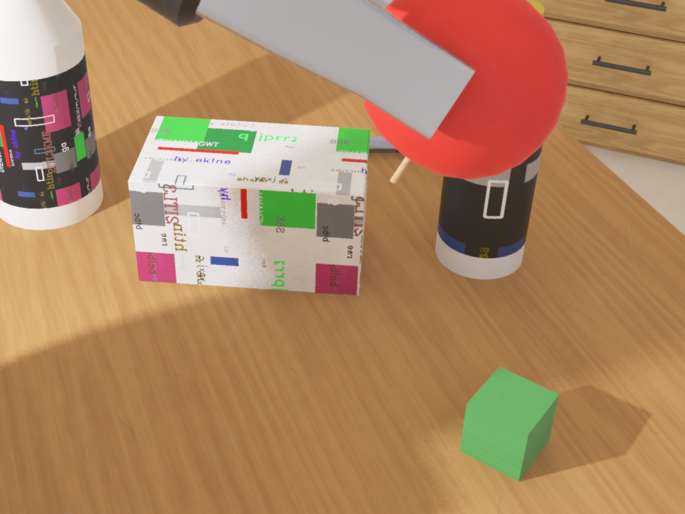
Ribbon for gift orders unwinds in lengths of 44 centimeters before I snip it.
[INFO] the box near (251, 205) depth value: 53 centimeters
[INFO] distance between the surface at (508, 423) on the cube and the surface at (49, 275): 27 centimeters
